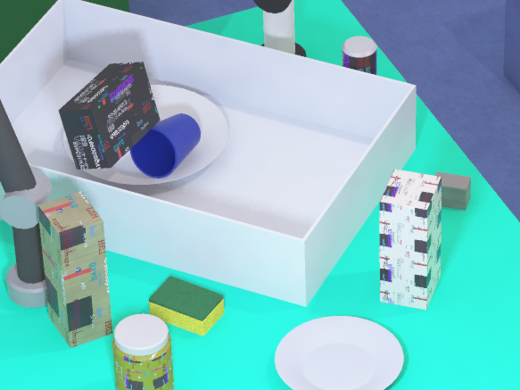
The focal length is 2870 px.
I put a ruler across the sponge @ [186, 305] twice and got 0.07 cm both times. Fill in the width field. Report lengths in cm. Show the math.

0.07 cm can't be right, so I'll go by the picture.
Distance from the camera ≈ 405.5 cm
Opposite edges: (178, 327), (194, 285)
Span in pixels = √((194 − 178)² + (327 − 285)²) = 45 px
Real span = distance from the camera × span in pixels ÷ focal length = 405.5 × 45 ÷ 2870 = 6.4 cm
